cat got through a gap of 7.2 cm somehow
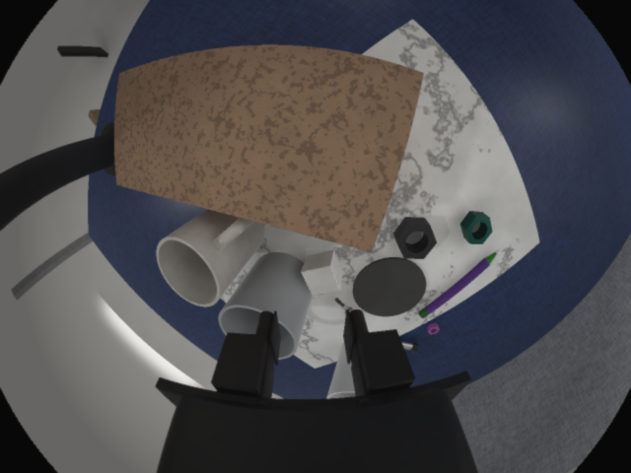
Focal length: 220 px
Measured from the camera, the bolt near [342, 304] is 26.9 cm away.
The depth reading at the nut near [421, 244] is 21.2 cm.
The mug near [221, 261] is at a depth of 16.4 cm.
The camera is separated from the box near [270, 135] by 11.8 cm.
